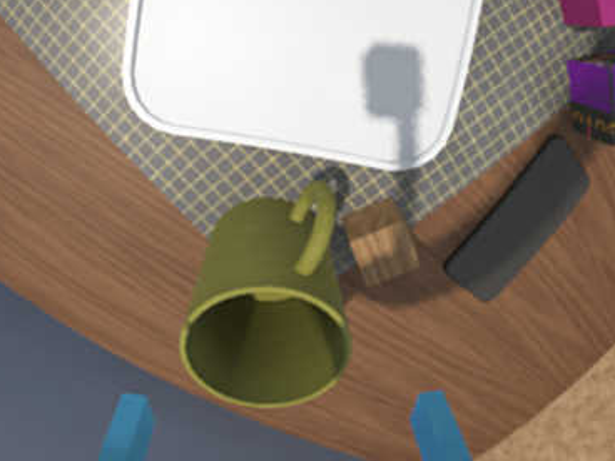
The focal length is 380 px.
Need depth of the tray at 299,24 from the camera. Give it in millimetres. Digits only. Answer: 214
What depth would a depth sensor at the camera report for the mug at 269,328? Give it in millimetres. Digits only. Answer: 275
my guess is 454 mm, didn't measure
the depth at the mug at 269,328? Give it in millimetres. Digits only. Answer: 275
